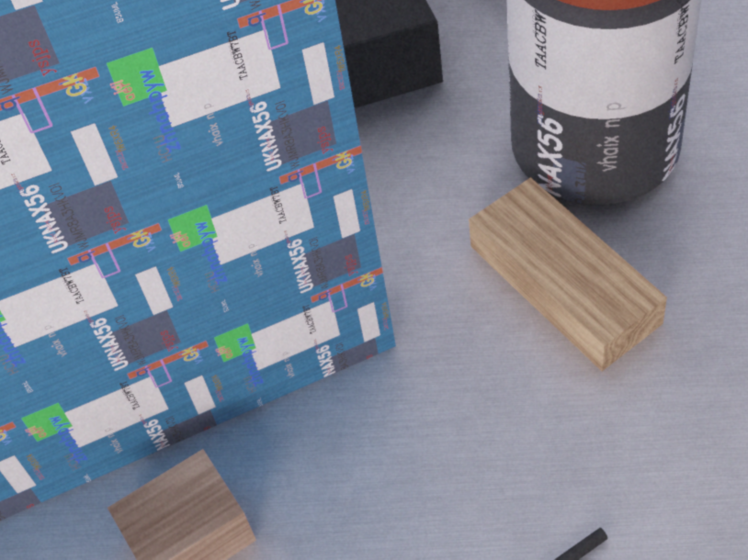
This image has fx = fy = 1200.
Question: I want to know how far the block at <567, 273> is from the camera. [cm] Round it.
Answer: Roughly 49 centimeters.

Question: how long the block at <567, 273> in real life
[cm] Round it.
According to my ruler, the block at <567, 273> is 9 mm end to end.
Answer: Roughly 9 centimeters. The 9 mm figure must have the wrong number or unit.

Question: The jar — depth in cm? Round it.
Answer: 45 centimeters, roughly.

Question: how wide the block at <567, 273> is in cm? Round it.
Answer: Close to 4 centimeters.

